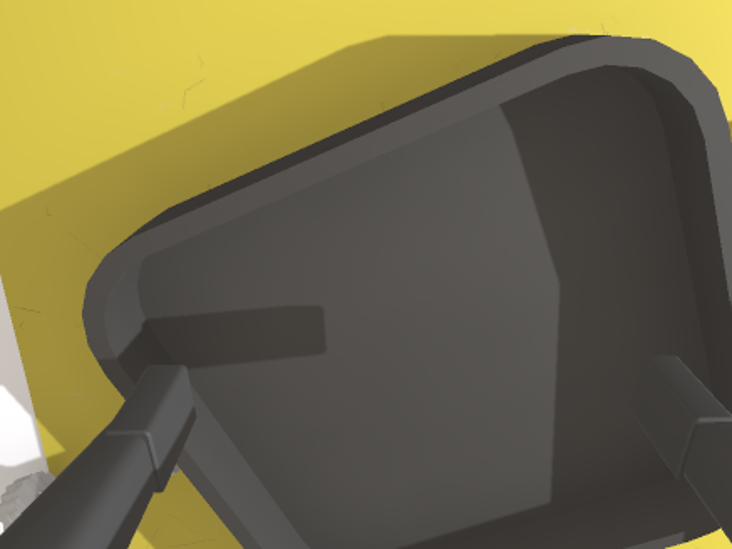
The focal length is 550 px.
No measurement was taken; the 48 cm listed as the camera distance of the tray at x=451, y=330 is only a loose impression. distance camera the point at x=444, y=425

19.5 cm.

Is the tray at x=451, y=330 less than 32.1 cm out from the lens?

Yep.

